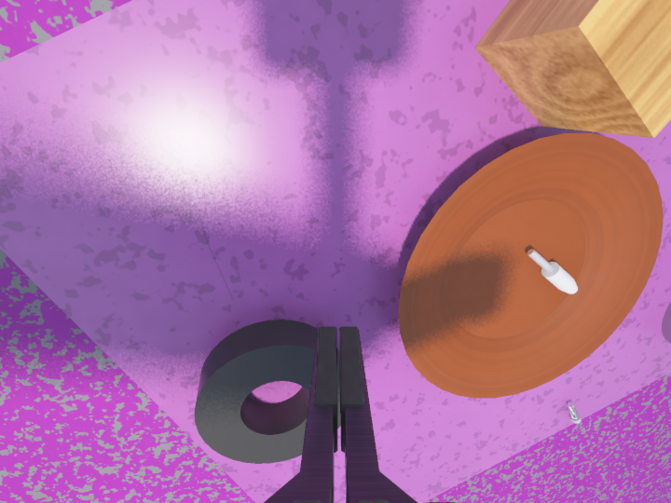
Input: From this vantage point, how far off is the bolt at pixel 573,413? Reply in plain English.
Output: Its depth is about 0.24 meters.
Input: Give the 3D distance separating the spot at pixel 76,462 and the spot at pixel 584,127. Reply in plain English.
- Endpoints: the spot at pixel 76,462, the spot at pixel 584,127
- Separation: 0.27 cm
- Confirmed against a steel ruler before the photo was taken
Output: About 0.267 meters, going by the photo. Is 0.27 cm a typo?
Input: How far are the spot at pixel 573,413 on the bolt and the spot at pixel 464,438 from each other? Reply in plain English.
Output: The distance is about 0.078 meters.
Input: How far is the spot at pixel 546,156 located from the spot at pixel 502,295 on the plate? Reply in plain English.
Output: roughly 0.073 meters
